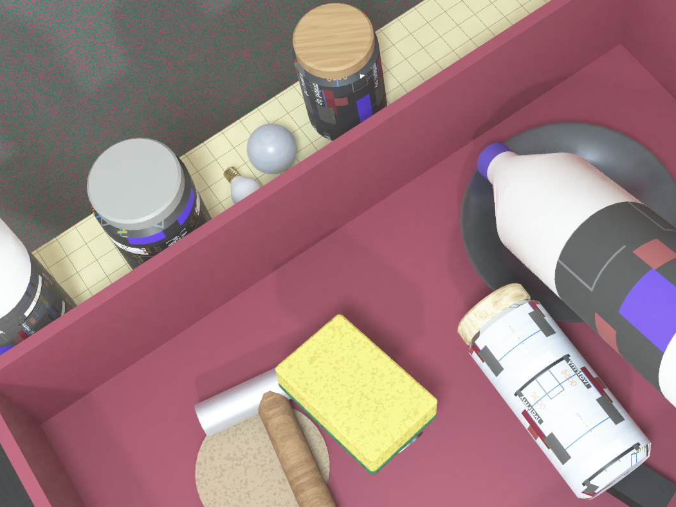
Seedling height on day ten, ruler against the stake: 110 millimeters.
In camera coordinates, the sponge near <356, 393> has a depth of 789 millimeters.
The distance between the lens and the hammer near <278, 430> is 858 millimeters.
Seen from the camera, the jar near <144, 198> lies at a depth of 816 millimeters.
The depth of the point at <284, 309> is 928 millimeters.
